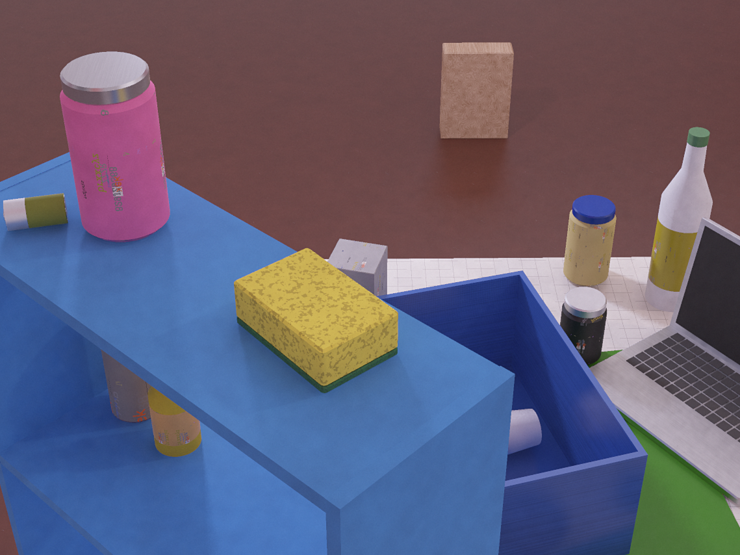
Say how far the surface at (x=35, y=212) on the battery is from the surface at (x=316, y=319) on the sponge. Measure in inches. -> Approximately 11.8in.
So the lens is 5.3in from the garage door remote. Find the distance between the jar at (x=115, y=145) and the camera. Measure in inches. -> Approximately 36.7in.
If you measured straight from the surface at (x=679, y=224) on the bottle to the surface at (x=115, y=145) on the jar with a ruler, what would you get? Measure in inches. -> Approximately 41.7in.
